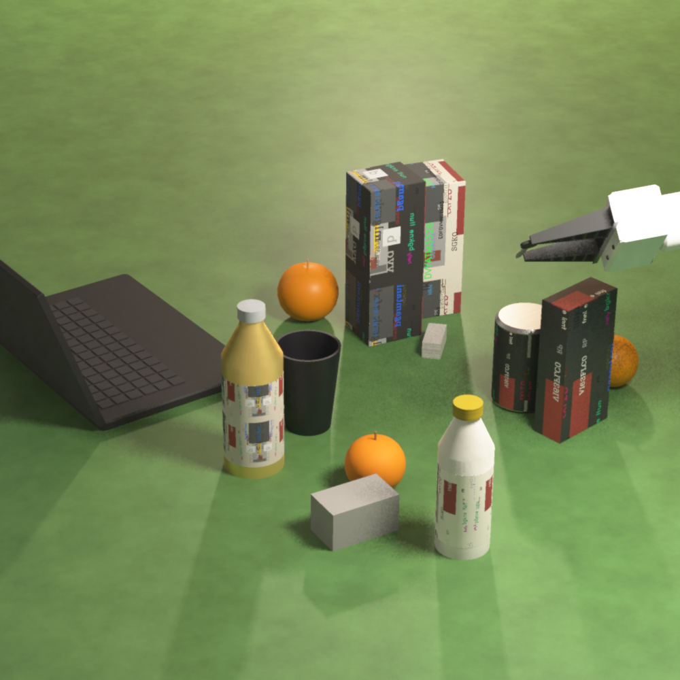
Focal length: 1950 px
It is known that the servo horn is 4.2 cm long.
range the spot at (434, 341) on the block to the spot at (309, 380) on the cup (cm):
25
